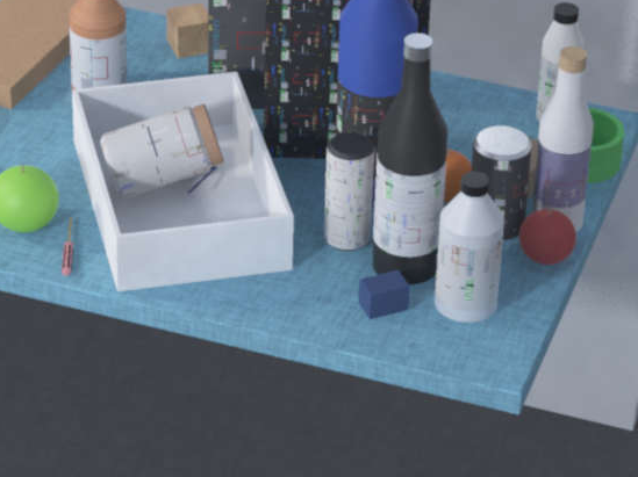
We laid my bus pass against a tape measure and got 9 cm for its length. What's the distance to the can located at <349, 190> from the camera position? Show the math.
Actual size ≈ 13.9 cm
Edges: (347, 250), (351, 133)
Size in the image = sqrt((351 - 347)^2 + (250 - 133)^2) = 117 px
Focal length ≈ 2660 px
Depth = focal length * actual size / size in the image = 2660 * 13.9 / 117 = 316.0 cm
